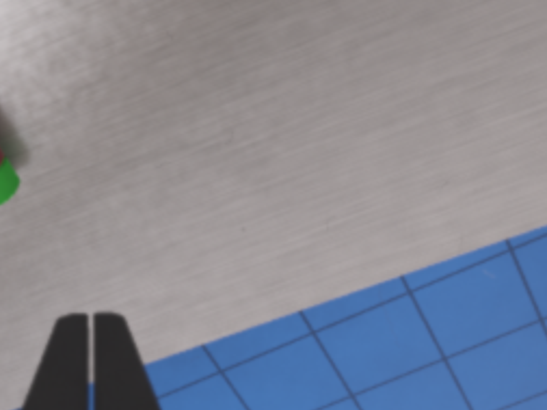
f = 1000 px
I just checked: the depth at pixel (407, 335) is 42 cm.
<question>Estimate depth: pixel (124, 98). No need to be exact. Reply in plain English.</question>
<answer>Pixel (124, 98) is at a depth of 34 cm.</answer>
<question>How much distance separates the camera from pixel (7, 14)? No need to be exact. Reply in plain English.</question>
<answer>Seen from the camera, pixel (7, 14) lies at a depth of 31 cm.</answer>
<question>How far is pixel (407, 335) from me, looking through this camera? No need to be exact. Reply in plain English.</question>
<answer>The distance between the lens and pixel (407, 335) is 42 cm.</answer>
